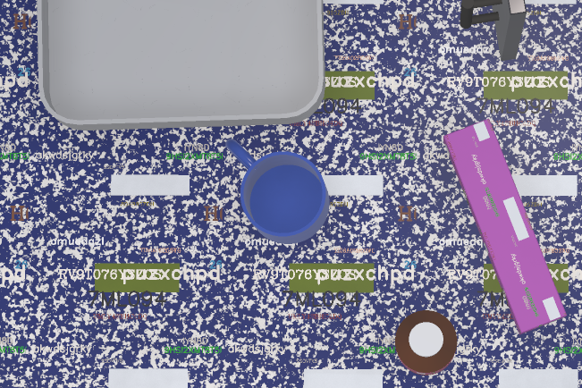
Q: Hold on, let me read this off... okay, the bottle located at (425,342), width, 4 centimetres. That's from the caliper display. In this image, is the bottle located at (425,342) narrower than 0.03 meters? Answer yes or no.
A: No.
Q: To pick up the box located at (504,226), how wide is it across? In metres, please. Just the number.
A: 0.03
